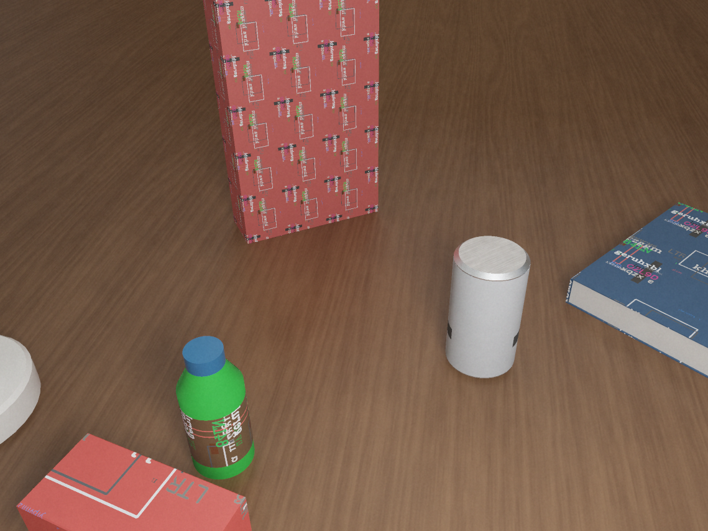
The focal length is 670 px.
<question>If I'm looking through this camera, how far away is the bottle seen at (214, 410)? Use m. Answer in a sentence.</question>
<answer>The camera is separated from the bottle seen at (214, 410) by 0.494 m.</answer>
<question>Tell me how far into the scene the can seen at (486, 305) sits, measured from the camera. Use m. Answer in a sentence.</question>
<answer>In camera coordinates, the can seen at (486, 305) has a depth of 0.572 m.</answer>
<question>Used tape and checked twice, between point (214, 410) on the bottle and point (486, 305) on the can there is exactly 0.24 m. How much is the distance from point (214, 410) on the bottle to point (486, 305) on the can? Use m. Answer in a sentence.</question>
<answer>The Euclidean distance from point (214, 410) on the bottle to point (486, 305) on the can measures 0.24 m.</answer>
